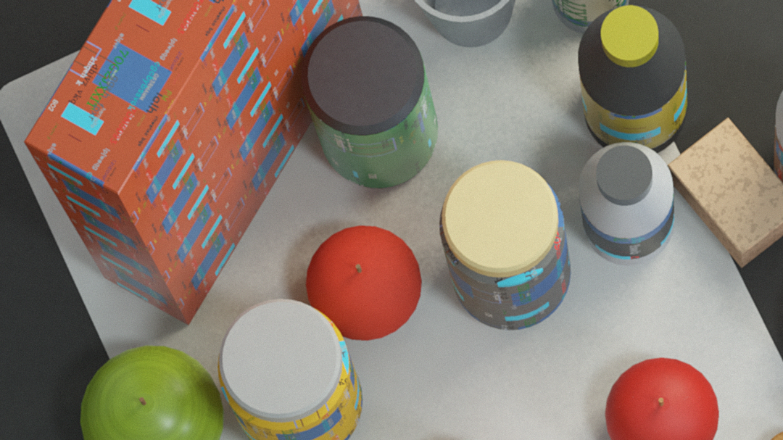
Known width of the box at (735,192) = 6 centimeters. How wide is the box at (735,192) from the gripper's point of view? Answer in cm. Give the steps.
Actual span = 6.0 cm (from the question)
So the width is 6.0 cm.
